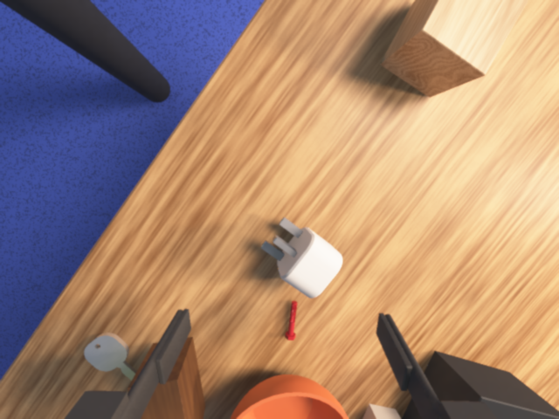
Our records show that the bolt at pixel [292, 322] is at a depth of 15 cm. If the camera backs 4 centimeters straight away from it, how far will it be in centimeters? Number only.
19
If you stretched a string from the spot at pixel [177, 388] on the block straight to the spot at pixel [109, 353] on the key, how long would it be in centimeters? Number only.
5.4
